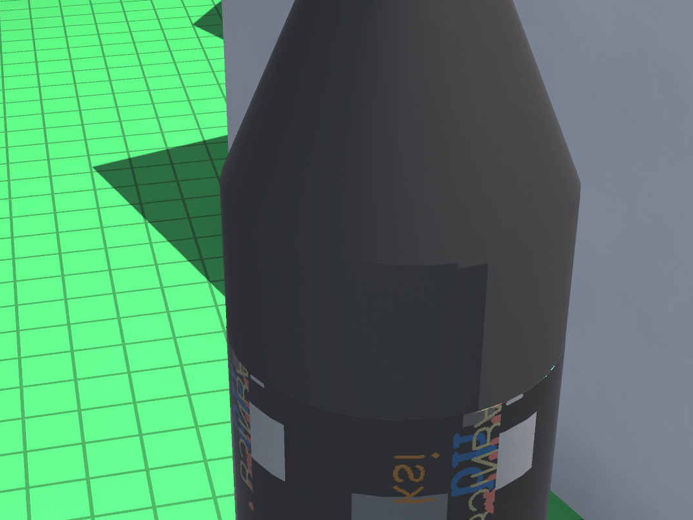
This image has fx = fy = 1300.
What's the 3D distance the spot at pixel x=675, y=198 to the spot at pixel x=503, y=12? Approximately 14.9 cm.
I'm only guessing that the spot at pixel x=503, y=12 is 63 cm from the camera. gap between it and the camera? Close to 24.8 cm.
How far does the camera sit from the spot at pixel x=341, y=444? The spot at pixel x=341, y=444 sits about 26.6 cm away.
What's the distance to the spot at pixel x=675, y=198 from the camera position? About 37.8 cm.
